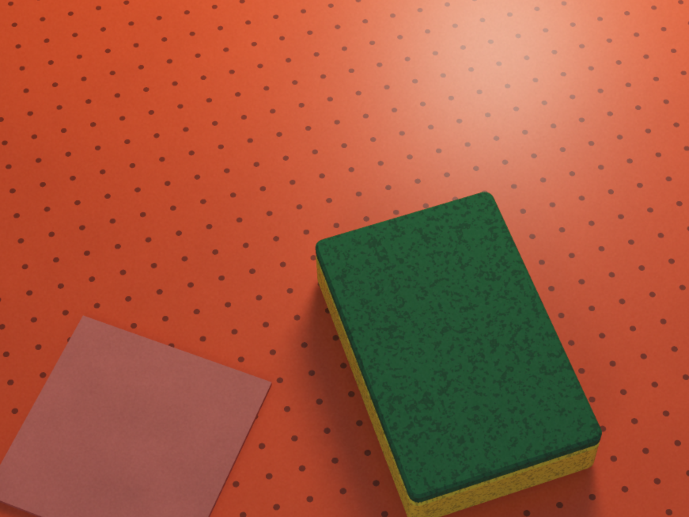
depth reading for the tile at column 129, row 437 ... 58 centimeters
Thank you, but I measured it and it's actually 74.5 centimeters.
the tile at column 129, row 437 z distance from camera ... 74.5 centimeters
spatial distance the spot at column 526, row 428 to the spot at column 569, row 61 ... 24.1 centimeters
